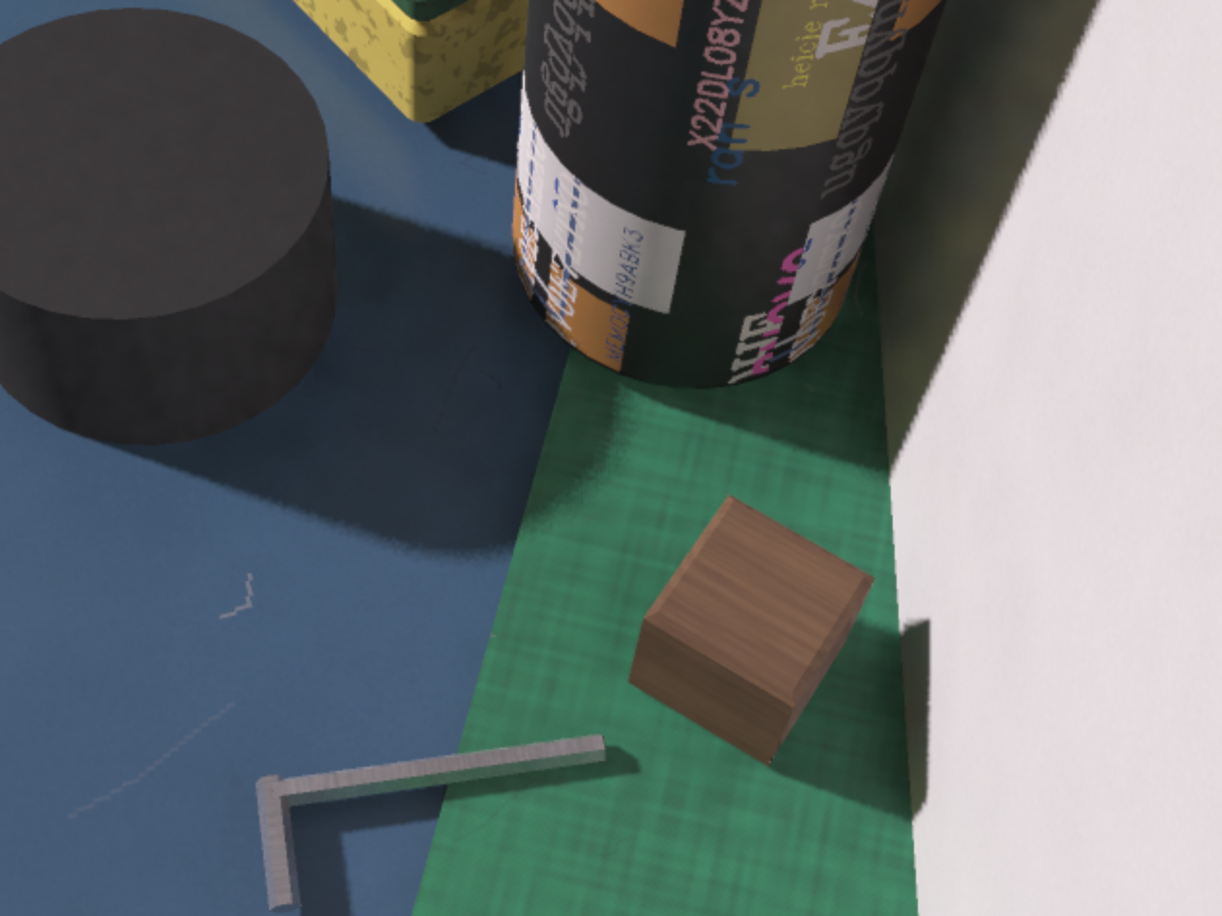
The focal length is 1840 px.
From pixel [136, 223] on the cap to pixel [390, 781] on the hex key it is 8 cm.
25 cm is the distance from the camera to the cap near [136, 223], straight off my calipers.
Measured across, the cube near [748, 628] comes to 2 cm.
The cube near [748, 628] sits 24 cm from the camera.
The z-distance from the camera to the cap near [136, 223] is 25 cm.
